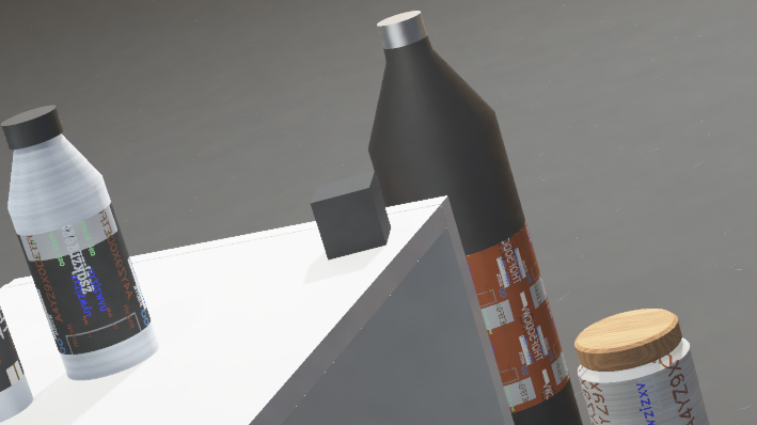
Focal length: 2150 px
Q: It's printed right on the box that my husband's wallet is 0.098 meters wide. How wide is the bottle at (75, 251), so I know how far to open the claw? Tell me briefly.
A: About 0.051 meters across.
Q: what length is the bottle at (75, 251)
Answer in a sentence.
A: I make the bottle at (75, 251) about 0.143 meters.
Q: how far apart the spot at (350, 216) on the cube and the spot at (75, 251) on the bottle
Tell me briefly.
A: Estimated: 0.172 meters.
